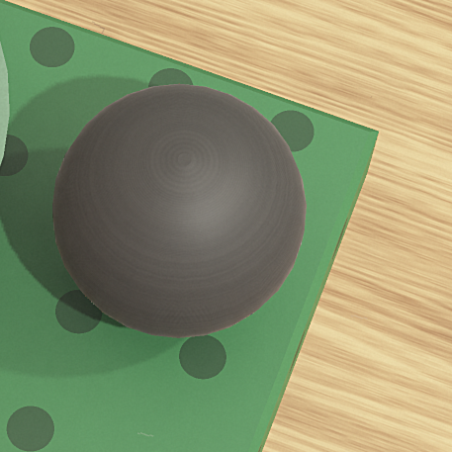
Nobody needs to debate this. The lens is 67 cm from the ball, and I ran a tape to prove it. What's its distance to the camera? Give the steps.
Distance from the camera = 67.0 cm (as stated)
Answer: 67.0 cm
